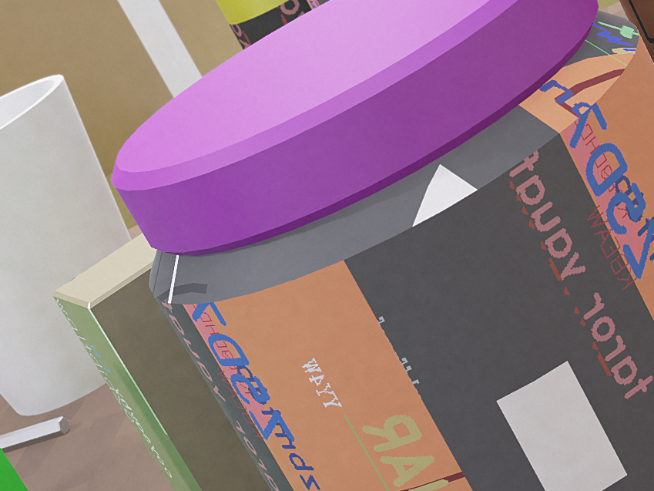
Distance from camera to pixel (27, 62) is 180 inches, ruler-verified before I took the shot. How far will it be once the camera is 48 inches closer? 132 inches
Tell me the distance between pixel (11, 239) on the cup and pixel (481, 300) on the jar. 11.1 inches
